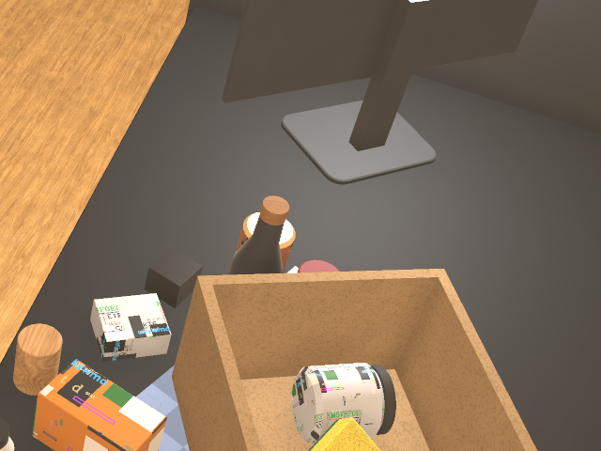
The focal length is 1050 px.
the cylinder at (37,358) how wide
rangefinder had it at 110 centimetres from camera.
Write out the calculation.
Depth ≈ 110.0 cm, as given
Opposite edges: (15, 357), (58, 362)
Span in the image = √((58 − 15)² + (362 − 357)²) = 43 px
True span = depth × span in the image ÷ focal length = 110.0 × 43 ÷ 1050 = 4.5 cm
